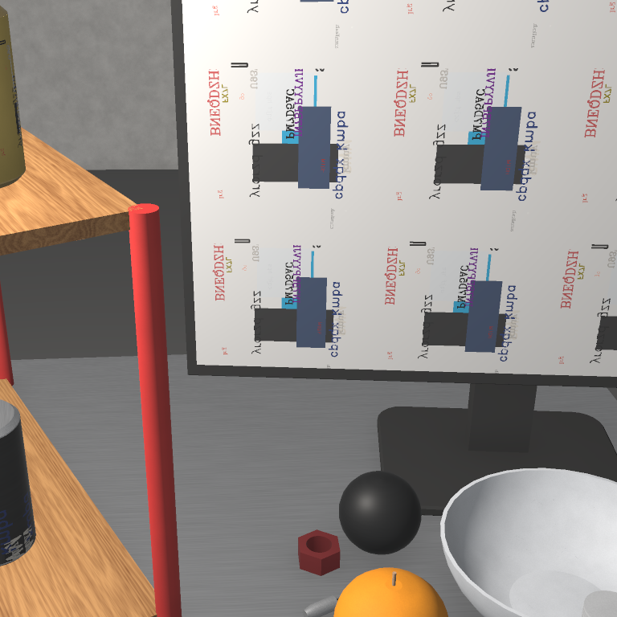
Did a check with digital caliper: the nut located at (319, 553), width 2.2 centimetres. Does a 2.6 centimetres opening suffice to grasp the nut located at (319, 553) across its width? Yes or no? Yes.
